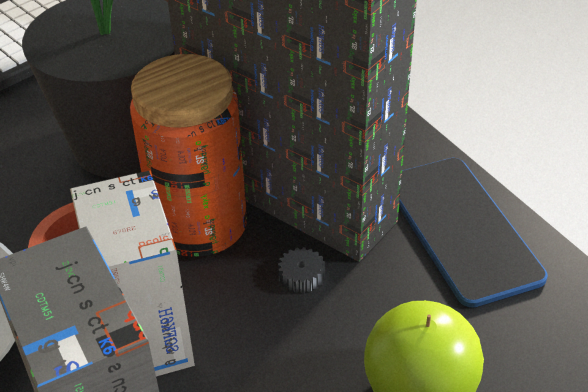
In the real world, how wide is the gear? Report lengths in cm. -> 3.7 cm
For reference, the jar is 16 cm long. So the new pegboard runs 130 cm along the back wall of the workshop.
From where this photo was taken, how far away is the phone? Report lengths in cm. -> 73.3 cm
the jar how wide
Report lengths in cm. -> 7.6 cm
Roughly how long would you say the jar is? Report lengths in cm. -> 16 cm
